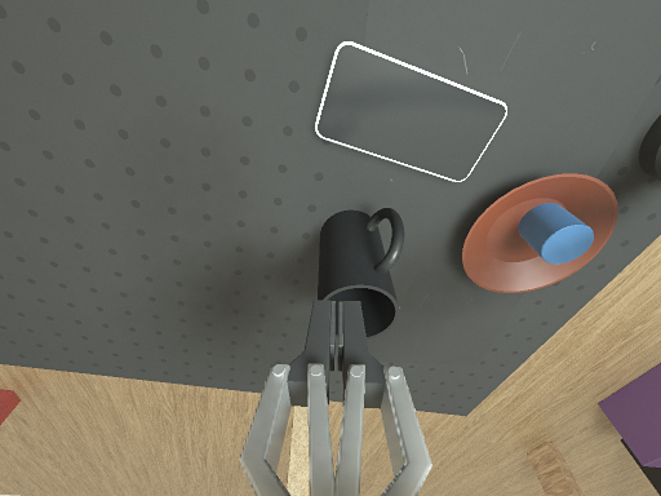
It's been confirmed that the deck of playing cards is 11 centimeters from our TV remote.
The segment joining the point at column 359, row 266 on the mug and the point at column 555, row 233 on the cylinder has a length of 19.1 centimeters.
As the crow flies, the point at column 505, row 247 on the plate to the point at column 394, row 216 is 17.3 centimeters.
